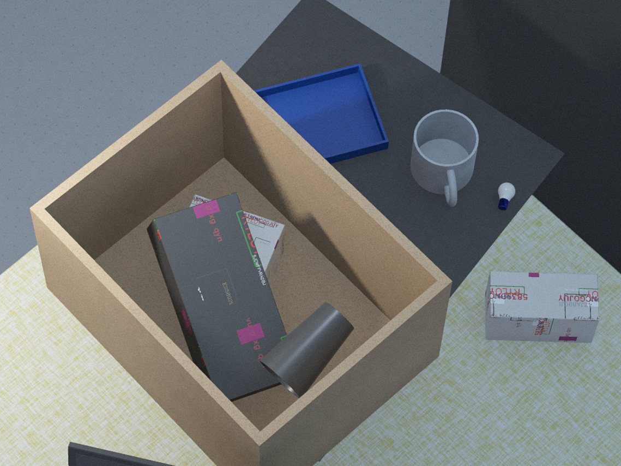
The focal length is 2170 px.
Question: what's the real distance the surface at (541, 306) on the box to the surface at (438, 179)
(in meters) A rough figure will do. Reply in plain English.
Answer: That's roughly 0.2 m.

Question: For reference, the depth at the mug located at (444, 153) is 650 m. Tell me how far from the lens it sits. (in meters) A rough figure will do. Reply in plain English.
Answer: Roughly 2.8 m. The 650 m figure must have the wrong number or unit.

